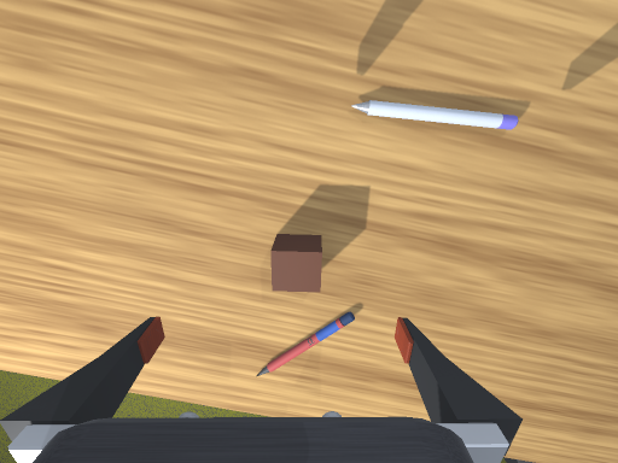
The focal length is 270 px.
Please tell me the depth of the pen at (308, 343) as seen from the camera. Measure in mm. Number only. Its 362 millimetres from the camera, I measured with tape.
362
